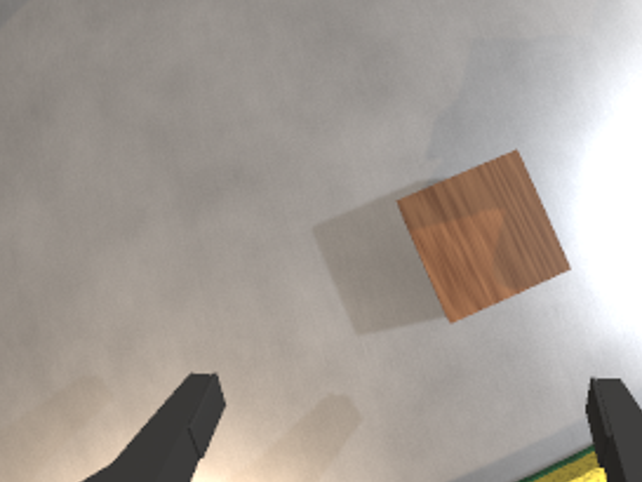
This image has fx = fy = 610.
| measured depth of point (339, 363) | 0.21 metres. |
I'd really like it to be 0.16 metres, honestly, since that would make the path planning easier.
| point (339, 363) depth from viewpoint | 0.21 metres. |
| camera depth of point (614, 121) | 0.2 metres. |
